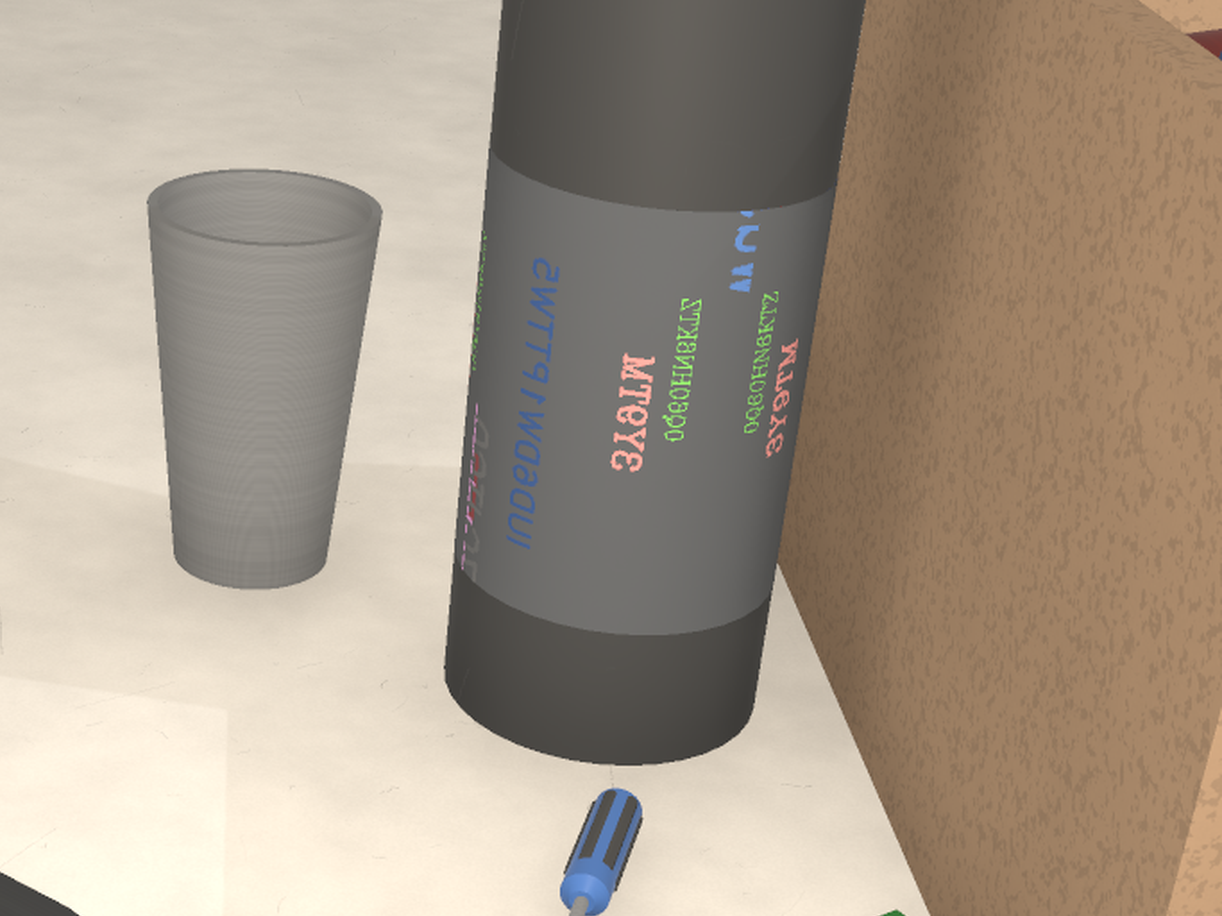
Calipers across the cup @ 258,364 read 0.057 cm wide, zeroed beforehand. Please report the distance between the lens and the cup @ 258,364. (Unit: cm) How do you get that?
0.057 cm can't be right, so I'll go by the picture.
Physical size: about 5.7 cm
Edge pixels: (162, 385), (356, 371)
Size in the image = sqrt((356 - 162)^2 + (385 - 371)^2) = 195 px
Focal length: about 2310 px
Depth = focal length * physical size / size in the image = 2310 * 5.7 / 195 = 67.5 cm
